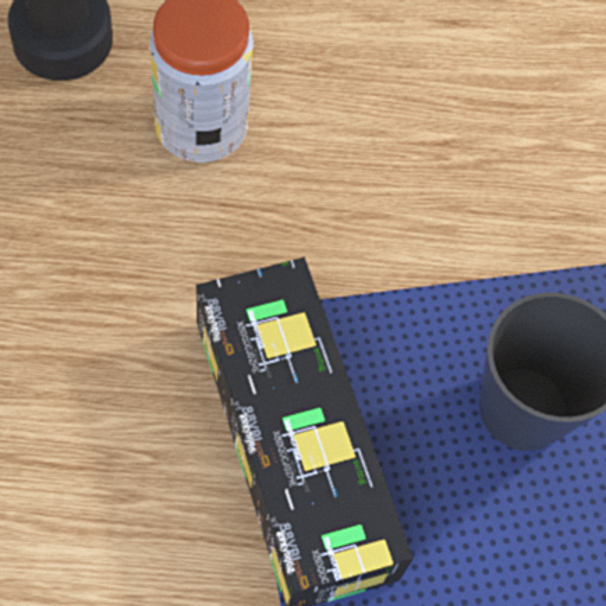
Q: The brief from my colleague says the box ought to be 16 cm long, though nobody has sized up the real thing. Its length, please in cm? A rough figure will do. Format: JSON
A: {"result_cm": 22}
